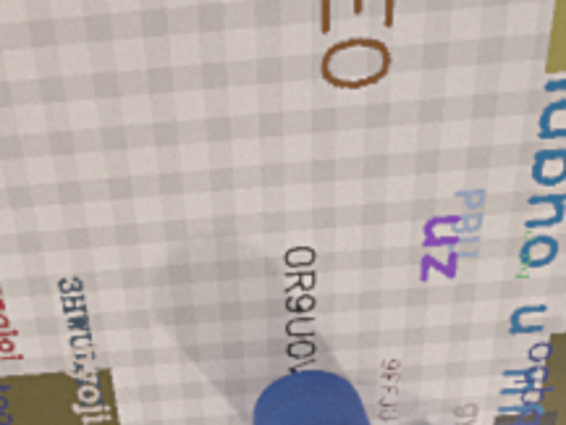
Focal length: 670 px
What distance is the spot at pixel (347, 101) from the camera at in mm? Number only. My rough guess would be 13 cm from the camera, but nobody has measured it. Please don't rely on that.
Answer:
178
